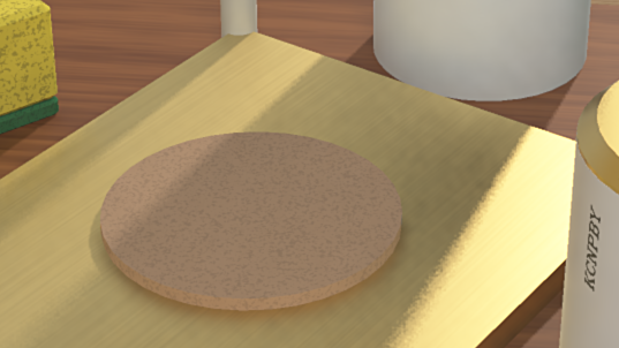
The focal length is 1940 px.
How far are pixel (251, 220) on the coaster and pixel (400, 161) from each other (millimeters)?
59mm.
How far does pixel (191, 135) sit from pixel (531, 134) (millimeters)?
108mm.
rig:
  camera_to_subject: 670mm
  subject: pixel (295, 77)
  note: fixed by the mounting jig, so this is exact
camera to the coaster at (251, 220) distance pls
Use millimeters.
588mm.
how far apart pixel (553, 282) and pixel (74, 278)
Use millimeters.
142mm.
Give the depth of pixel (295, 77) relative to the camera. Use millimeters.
670mm.
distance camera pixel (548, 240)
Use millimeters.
586mm.
